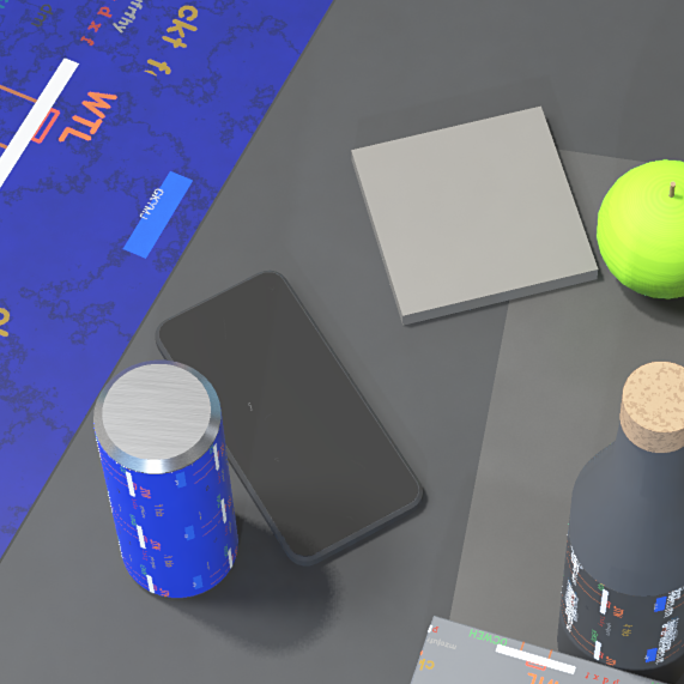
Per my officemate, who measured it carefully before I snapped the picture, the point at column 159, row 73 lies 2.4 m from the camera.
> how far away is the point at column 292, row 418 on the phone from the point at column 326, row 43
About 0.21 m.
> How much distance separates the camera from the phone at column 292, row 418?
About 1.29 m.
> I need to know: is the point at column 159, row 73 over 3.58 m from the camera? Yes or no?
No.
